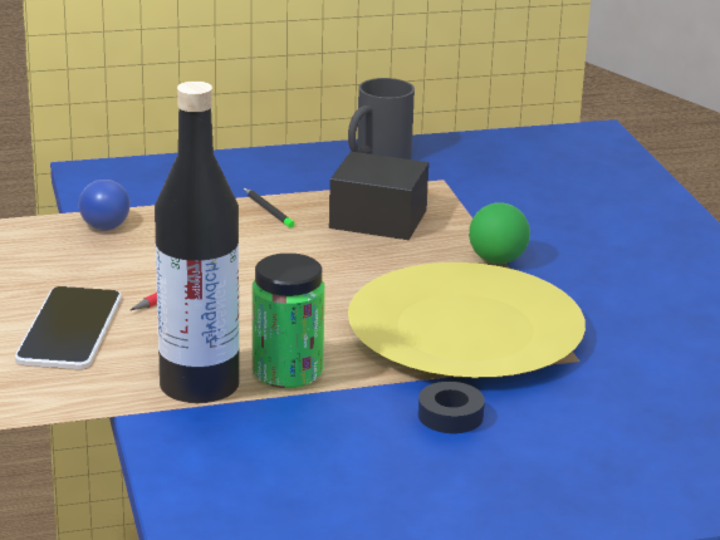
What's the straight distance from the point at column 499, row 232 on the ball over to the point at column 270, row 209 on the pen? 0.29 meters
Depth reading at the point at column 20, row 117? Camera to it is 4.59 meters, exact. 4.59 meters
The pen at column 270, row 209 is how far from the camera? 2 meters
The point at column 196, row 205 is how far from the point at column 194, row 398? 0.2 meters
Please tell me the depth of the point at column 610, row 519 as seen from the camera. 1.49 meters
